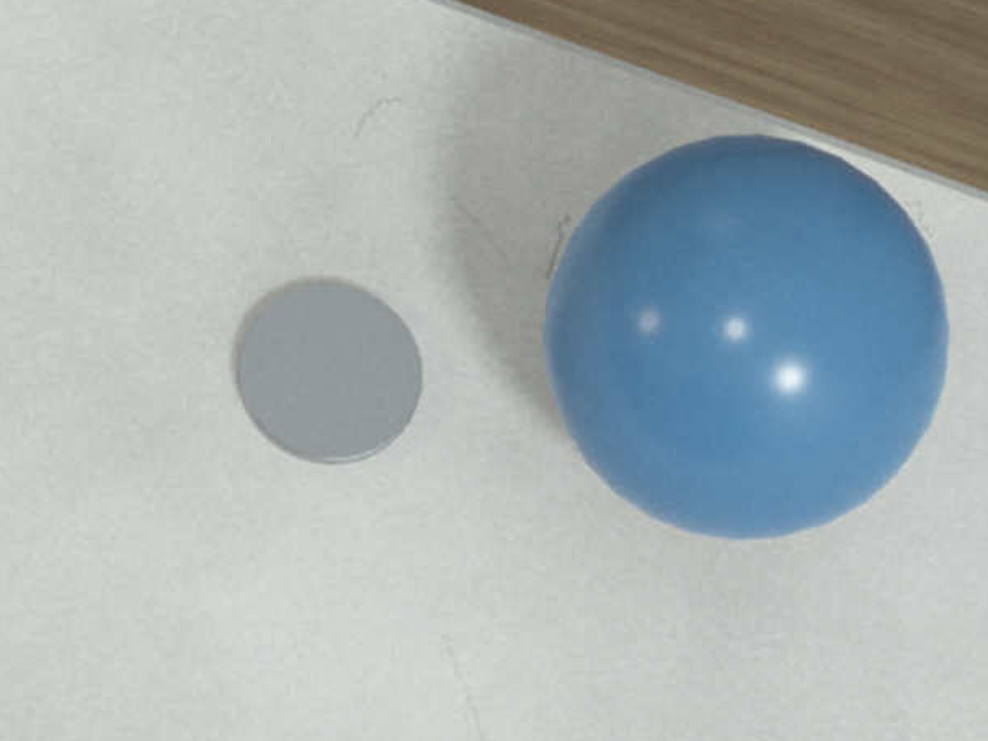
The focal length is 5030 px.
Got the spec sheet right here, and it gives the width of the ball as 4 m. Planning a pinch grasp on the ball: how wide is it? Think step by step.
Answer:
4 m can't be right, so I'll go by the picture.
Depth ~ 52.2 cm
Edges: (579, 226), (913, 448)
Size in pixels = sqrt((913 - 579)**2 + (448 - 226)**2) = 401 px
Actual size = depth * size in pixels / focal length = 52.2 * 401 / 5030 = 4.2 cm
